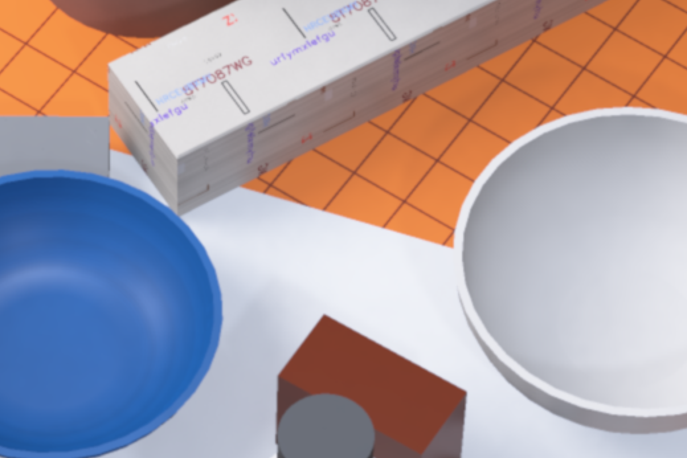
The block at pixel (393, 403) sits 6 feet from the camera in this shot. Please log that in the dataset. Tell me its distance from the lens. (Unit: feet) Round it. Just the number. 6
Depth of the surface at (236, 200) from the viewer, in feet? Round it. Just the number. 6
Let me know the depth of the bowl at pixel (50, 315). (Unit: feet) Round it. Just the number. 6
